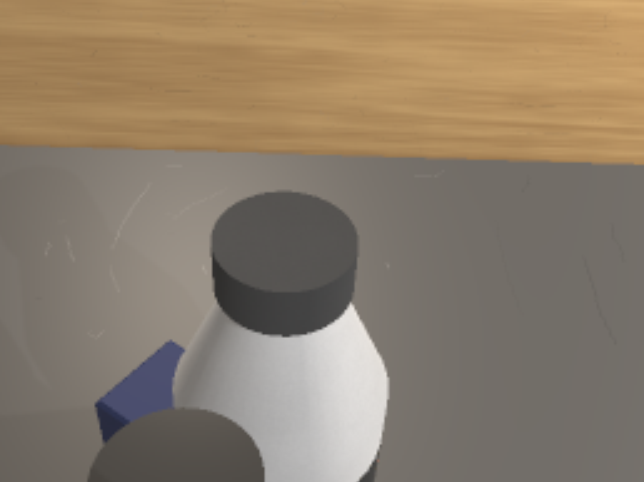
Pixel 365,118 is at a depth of 0.726 m.
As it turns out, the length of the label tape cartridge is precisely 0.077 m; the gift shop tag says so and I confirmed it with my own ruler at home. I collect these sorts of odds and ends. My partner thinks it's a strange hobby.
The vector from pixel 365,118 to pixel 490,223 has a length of 0.317 m.
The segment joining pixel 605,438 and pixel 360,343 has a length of 0.179 m.
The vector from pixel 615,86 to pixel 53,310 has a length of 0.506 m.
